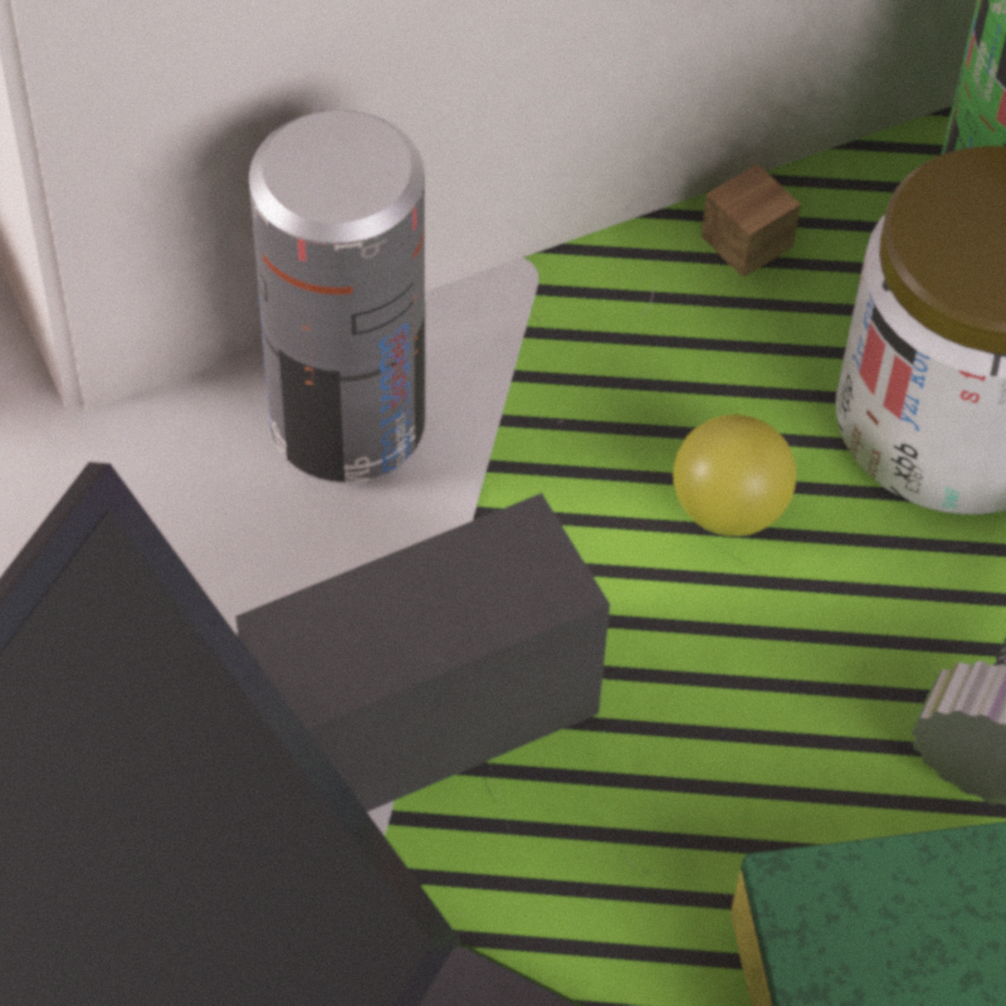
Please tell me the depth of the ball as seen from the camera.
34in

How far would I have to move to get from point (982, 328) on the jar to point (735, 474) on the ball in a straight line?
3.7in

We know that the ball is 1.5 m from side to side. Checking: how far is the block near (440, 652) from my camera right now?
31.2in

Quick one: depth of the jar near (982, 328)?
32.1in

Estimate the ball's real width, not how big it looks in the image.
That 1.5 m doesn't fit this picture. I'd estimate 1.5in.

